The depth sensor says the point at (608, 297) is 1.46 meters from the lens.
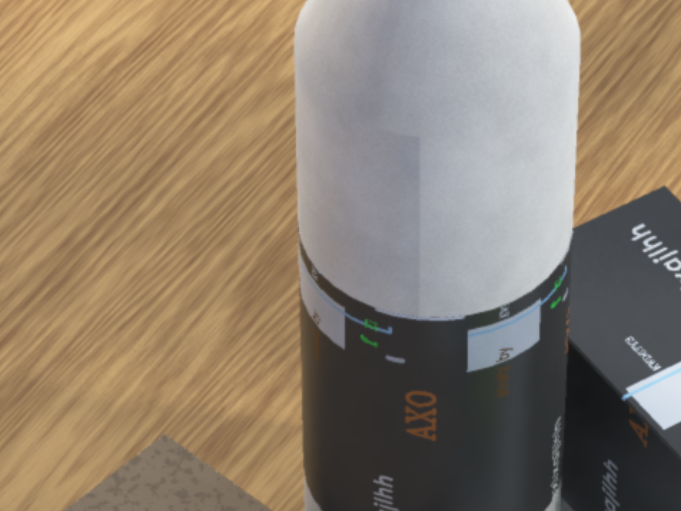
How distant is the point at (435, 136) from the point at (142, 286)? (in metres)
0.32 meters
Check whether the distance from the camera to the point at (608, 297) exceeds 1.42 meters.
yes
